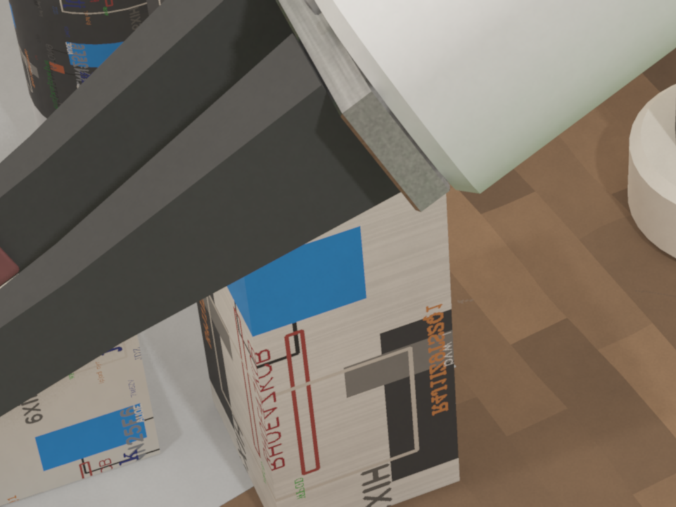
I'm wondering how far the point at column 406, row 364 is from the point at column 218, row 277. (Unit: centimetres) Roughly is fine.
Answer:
39
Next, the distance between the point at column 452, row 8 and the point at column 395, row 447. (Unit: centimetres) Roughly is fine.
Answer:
45
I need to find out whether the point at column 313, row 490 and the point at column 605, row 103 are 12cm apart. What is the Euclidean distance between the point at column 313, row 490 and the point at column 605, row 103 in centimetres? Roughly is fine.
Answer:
24
